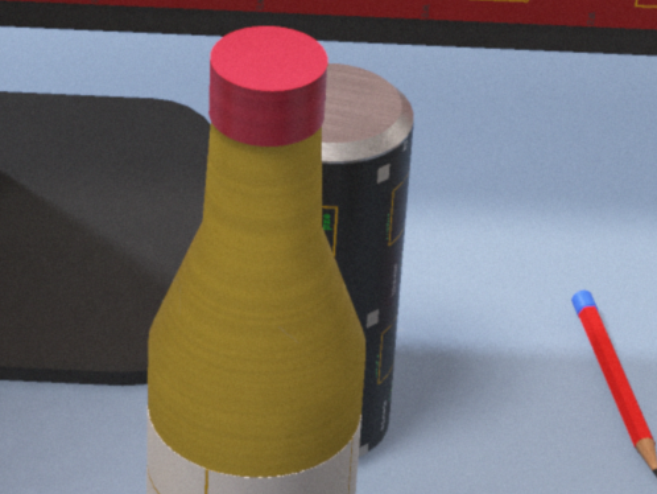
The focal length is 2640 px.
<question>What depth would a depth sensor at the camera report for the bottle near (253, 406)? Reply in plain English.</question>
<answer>70.2 cm from the camera.</answer>
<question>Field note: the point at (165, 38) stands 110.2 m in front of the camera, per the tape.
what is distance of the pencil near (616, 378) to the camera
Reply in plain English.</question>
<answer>It's 92.7 cm away.</answer>
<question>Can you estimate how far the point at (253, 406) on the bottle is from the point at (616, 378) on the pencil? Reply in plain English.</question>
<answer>Approximately 25.5 cm.</answer>
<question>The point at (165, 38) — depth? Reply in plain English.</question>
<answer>That 110.2 m doesn't fit this picture. I'd estimate 110.2 cm.</answer>
